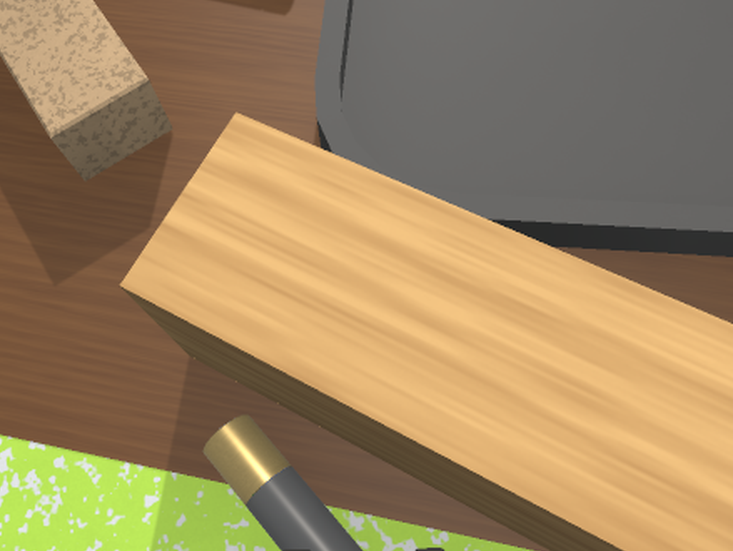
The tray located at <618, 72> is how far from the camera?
19.6 centimeters
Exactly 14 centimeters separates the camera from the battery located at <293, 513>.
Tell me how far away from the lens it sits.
14 centimeters
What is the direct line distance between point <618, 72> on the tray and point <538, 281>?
10.6 centimeters
